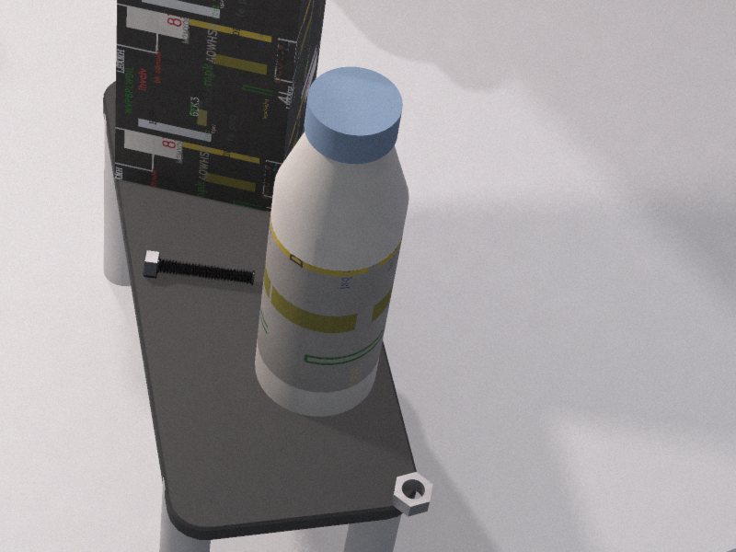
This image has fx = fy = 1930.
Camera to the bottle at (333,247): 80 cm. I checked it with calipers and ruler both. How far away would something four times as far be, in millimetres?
3200 millimetres
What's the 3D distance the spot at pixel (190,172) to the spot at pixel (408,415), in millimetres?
Roughly 197 millimetres
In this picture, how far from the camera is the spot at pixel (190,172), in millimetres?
Roughly 957 millimetres
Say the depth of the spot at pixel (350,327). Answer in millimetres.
Roughly 845 millimetres
